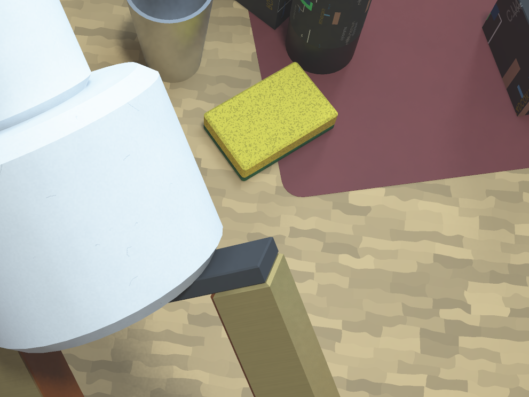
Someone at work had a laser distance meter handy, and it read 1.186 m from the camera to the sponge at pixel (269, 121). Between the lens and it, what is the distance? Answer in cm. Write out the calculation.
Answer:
Depth ≈ 118.6 cm, as given
No estimate is needed, so the answer is 118.6 cm.
